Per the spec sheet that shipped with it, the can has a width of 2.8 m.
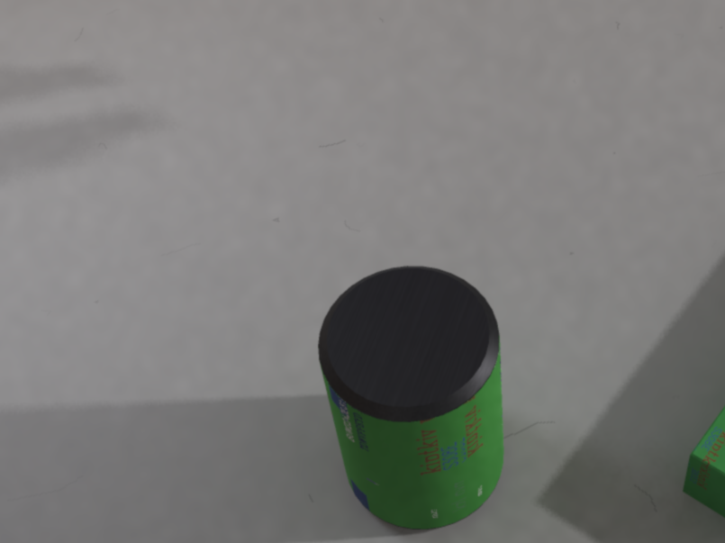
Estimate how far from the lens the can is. Roughly 21.5 in.
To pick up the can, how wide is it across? About 2.8 in, going by the photo. Is 2.8 m a typo?
